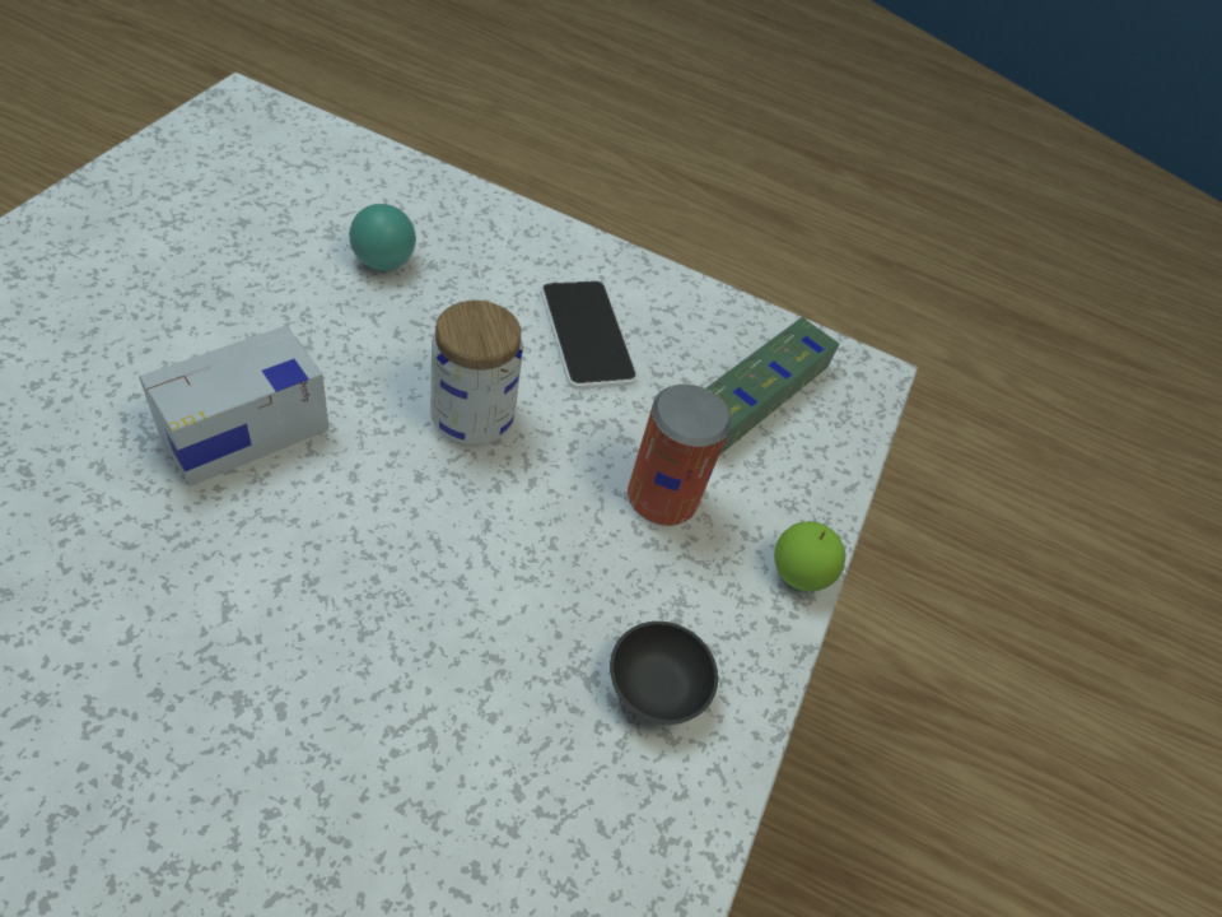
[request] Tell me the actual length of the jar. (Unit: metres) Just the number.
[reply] 0.127
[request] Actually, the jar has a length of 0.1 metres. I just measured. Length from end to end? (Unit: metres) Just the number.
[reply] 0.1
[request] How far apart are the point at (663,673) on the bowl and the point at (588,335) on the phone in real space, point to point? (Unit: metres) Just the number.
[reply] 0.291
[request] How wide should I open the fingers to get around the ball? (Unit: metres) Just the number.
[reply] 0.051
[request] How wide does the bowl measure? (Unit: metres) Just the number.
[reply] 0.065
